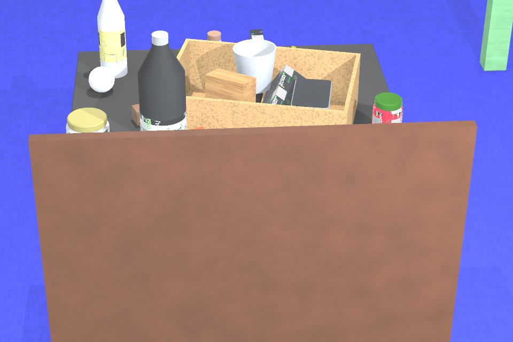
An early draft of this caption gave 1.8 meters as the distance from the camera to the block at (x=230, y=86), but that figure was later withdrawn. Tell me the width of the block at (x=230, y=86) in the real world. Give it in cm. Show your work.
Depth ≈ 239.9 cm
Endpoints: (229, 99), (232, 71)
Span in pixels = √((232 − 229)² + (99 − 71)²) = 28 px
Focal length ≈ 1160 px
Real span = depth × span in pixels ÷ focal length = 239.9 × 28 ÷ 1160 = 5.8 cm
